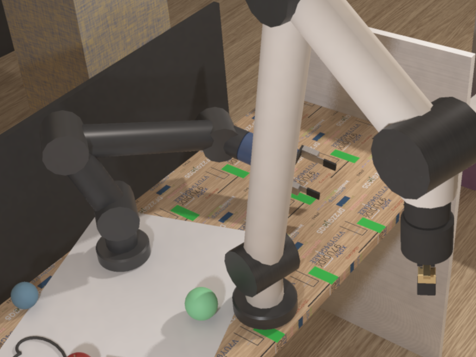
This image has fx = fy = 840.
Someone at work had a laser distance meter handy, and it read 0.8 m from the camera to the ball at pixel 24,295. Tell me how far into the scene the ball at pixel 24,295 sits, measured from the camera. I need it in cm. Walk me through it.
Depth = 80.0 cm (from the question)
So the depth is 80.0 cm.
